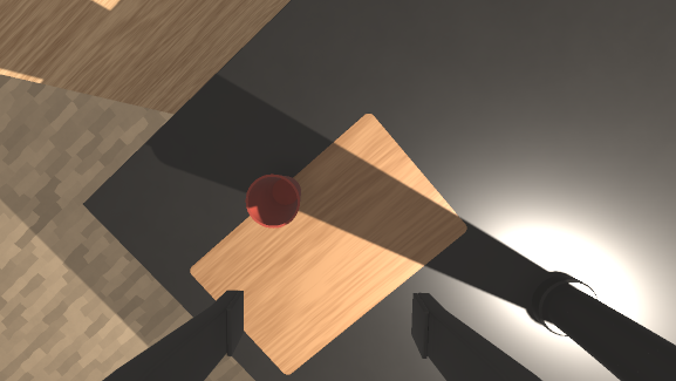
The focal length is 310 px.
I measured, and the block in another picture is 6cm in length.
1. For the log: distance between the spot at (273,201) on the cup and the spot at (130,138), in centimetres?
120.1 cm
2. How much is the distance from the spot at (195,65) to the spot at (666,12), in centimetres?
109.2 cm
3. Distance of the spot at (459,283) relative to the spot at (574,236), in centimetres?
18.8 cm
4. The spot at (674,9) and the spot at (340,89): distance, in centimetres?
48.7 cm
